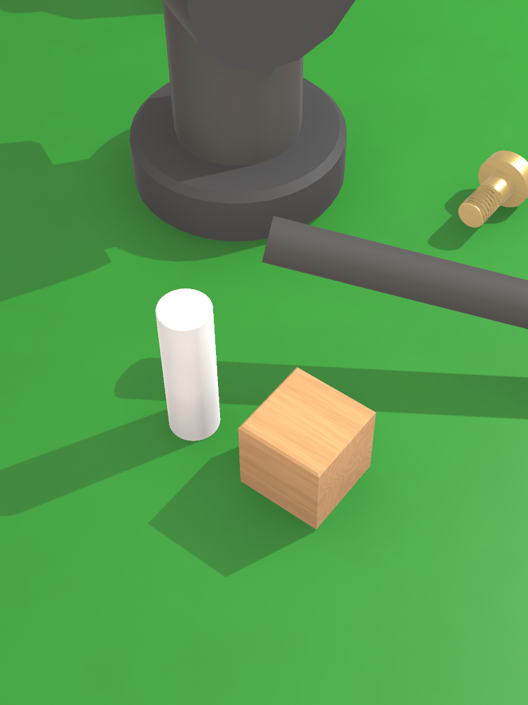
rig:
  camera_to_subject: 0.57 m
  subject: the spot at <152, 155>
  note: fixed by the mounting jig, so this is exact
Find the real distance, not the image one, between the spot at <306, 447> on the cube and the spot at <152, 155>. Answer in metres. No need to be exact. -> Approx. 0.2 m
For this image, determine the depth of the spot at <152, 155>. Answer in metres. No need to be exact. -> 0.57 m
